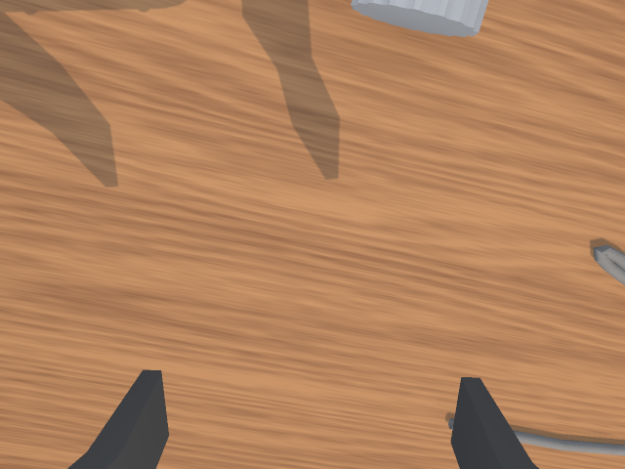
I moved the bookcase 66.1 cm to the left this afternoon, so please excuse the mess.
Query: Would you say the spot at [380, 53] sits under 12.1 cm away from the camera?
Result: No
